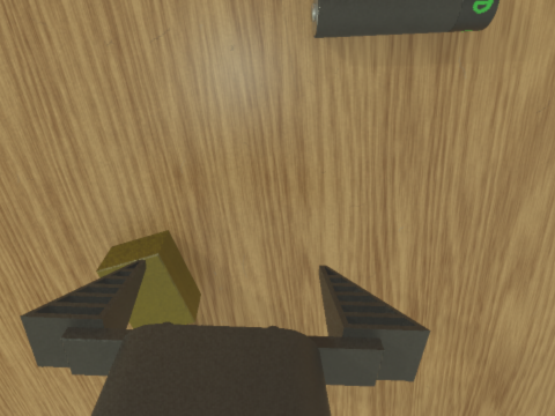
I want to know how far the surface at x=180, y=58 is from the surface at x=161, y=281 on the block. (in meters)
0.108 m
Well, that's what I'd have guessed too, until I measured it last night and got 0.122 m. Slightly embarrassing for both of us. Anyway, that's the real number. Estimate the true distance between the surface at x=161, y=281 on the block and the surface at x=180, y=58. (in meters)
0.122 m
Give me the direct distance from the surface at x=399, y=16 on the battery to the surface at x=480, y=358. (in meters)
0.249 m
